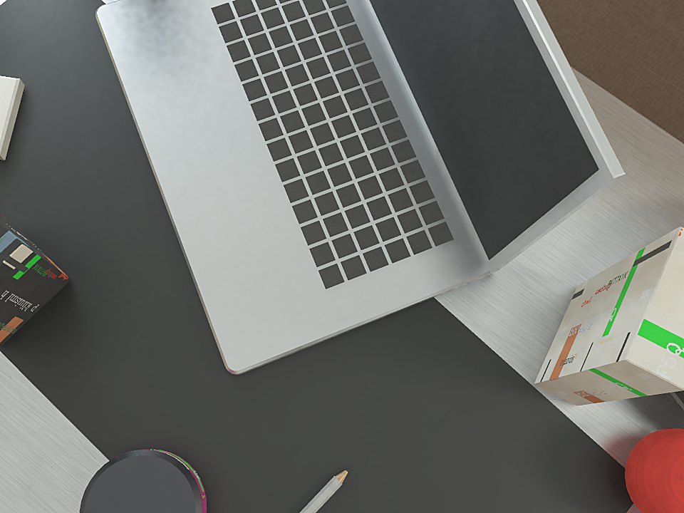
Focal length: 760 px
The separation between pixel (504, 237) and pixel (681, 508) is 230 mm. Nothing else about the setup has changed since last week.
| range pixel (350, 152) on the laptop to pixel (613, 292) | 243 mm. |
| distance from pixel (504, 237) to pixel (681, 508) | 230 mm. |
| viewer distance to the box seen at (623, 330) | 477 mm. |
